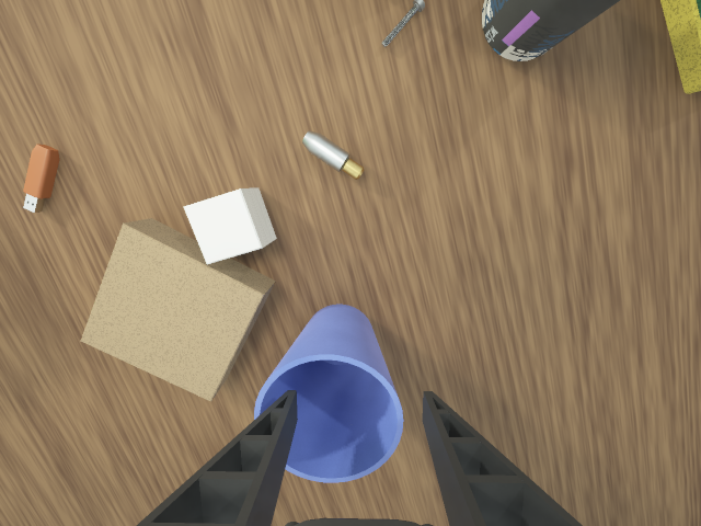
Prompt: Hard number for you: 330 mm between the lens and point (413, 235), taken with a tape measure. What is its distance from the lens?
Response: 330 mm.

